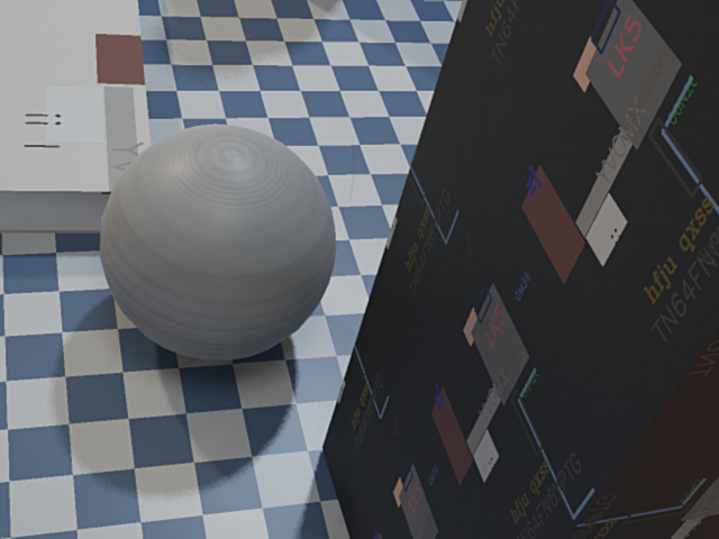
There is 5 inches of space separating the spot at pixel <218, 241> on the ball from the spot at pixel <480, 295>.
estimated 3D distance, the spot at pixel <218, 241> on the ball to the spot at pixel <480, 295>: 5 inches.
